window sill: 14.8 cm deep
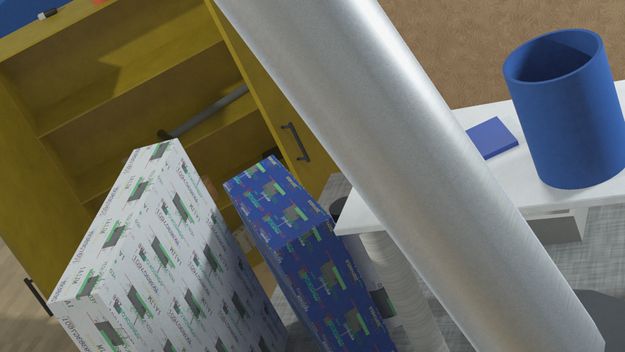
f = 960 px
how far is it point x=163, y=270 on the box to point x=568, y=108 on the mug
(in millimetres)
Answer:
400 millimetres
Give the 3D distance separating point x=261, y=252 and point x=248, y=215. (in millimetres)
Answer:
108 millimetres
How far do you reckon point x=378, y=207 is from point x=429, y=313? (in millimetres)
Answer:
354 millimetres
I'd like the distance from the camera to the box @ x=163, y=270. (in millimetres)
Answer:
884 millimetres
